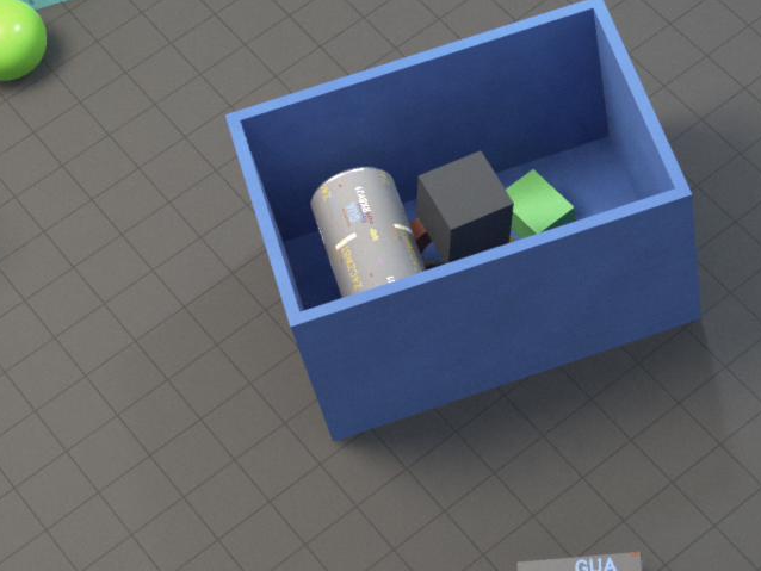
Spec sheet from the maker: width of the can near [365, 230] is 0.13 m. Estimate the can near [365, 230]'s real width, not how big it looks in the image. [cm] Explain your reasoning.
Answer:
Physical size = 13.0 cm (from the question)
There's nothing to calculate: the width is 13.0 cm.
